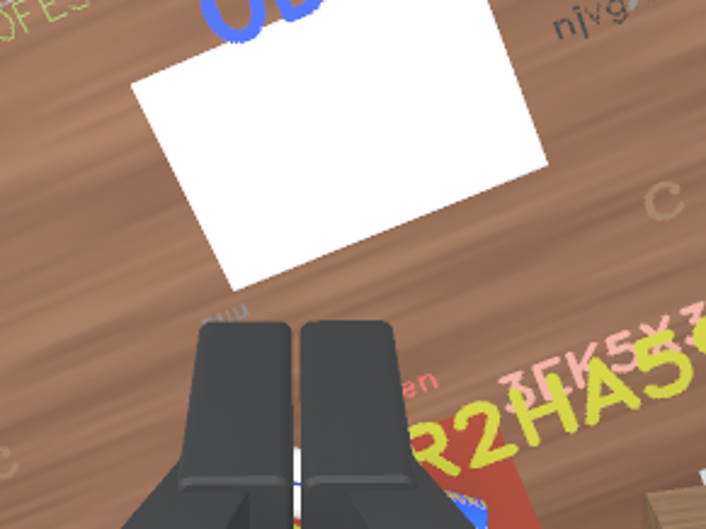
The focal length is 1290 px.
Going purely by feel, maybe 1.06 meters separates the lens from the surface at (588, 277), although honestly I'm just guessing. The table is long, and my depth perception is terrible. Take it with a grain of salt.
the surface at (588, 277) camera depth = 0.198 meters
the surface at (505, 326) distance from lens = 0.201 meters
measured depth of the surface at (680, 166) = 0.192 meters
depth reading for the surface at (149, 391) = 0.202 meters
